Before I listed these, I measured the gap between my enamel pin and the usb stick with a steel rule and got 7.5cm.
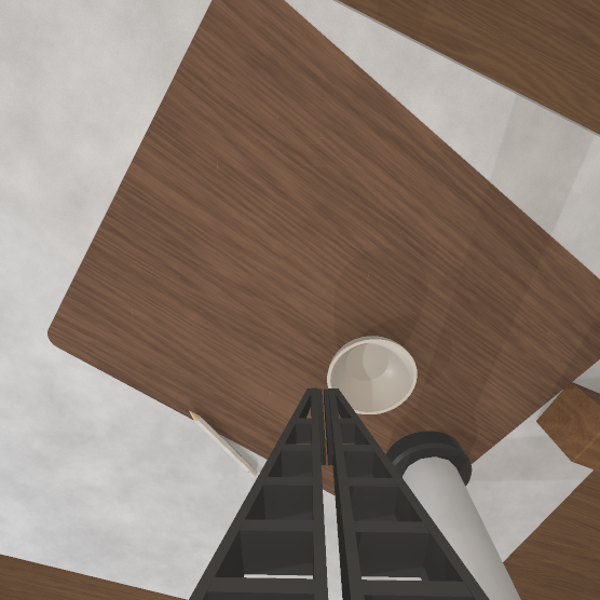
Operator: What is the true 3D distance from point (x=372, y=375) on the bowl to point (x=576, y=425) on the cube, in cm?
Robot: about 19.1cm
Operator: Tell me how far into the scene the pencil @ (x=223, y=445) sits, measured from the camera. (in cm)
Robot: about 37.2cm
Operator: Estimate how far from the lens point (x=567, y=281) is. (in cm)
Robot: about 30.8cm
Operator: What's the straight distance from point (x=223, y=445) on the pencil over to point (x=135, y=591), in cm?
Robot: about 208.6cm
